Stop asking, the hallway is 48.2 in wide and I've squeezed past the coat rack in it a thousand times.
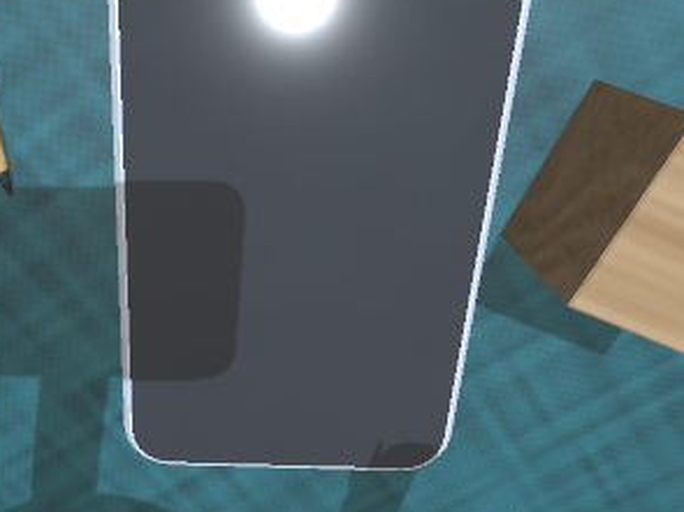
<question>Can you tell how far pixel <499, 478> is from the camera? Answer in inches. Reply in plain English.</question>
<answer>Looks like 7.5 in.</answer>
